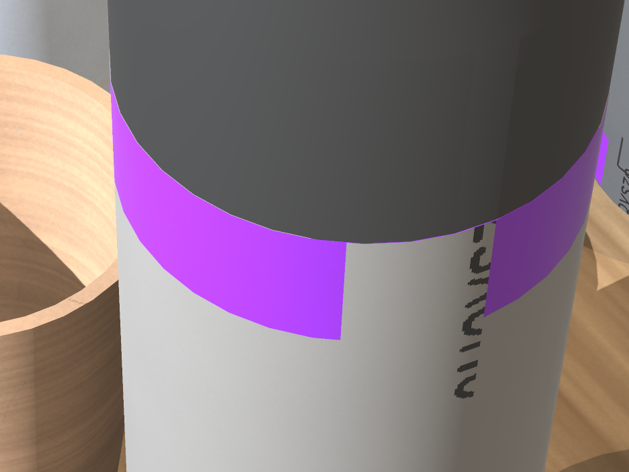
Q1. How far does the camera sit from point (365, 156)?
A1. 332 mm

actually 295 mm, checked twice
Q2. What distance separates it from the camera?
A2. 295 mm

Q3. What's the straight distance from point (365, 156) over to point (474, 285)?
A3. 32 mm

